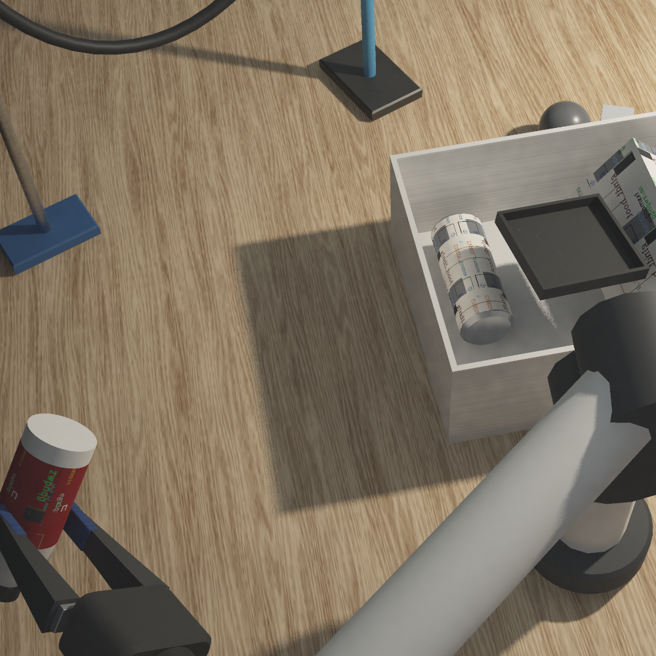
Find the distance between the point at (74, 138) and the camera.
133.3 cm
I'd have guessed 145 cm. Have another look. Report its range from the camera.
133.3 cm
